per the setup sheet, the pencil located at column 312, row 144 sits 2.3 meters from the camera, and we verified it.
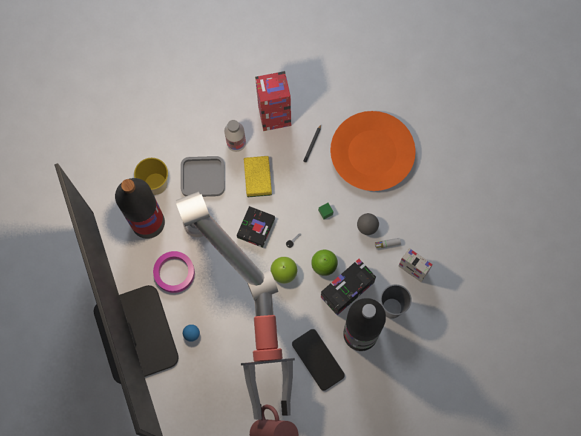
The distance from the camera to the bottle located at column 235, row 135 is 2.22 meters.
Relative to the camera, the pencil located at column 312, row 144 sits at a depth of 2.3 meters.
